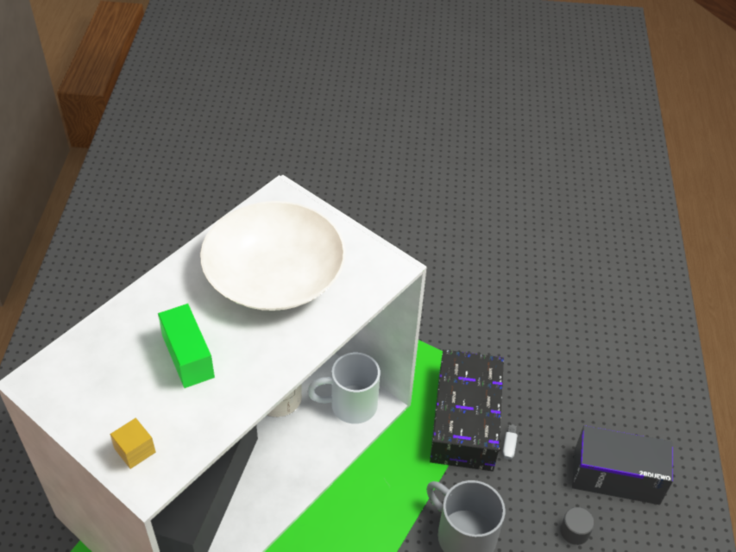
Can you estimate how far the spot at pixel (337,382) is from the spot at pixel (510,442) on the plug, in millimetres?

278

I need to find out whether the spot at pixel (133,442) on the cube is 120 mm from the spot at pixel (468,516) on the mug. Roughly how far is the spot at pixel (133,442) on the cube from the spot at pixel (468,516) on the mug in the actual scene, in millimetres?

554

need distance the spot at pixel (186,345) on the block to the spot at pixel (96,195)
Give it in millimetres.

780

